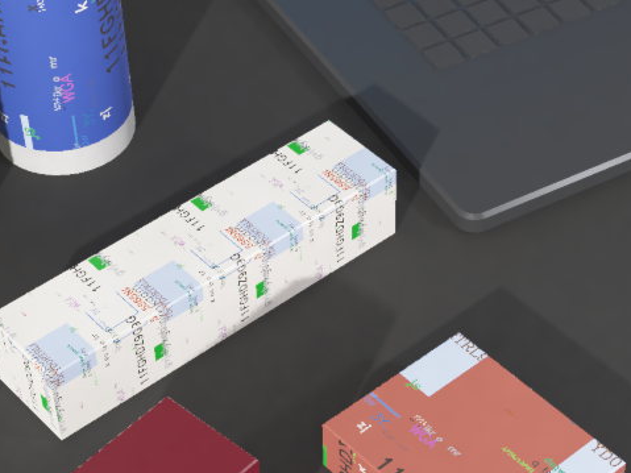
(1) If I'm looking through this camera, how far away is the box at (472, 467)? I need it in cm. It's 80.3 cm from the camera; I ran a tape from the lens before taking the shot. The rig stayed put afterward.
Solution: 80.3
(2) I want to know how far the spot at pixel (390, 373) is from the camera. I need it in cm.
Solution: 88.5
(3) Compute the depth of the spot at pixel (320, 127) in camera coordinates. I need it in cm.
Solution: 94.7
